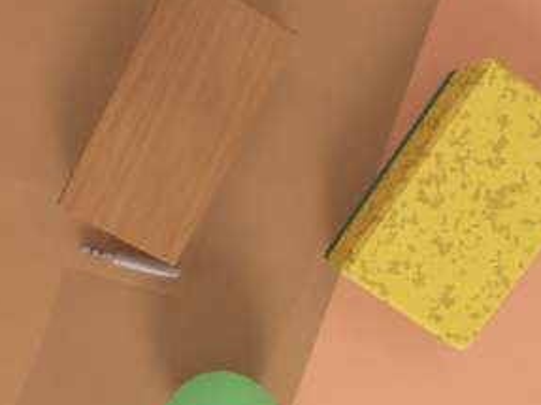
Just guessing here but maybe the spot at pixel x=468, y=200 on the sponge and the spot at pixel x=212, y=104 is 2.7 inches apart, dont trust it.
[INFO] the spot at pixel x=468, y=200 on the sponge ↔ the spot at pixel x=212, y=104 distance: 3.8 inches
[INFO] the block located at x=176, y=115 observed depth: 7.1 inches
